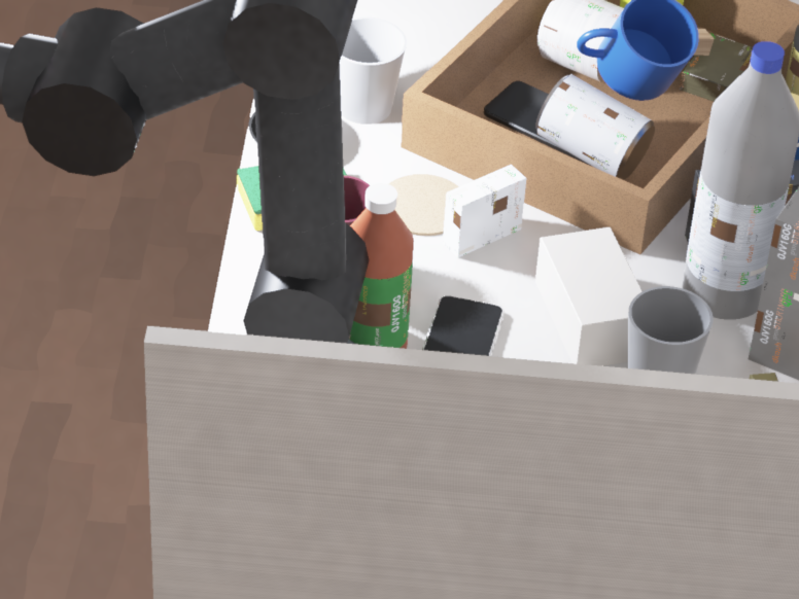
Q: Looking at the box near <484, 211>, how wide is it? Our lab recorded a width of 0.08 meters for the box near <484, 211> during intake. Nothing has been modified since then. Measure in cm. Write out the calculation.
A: Actual size: about 8.0 cm (as stated)
There's nothing to calculate: the width is 8.0 cm.
